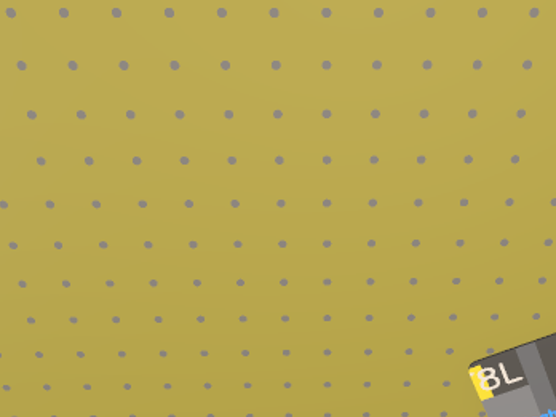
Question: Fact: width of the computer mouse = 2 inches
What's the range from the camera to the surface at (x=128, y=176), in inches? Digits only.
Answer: 7.6

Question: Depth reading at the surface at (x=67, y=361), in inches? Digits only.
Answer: 8.6

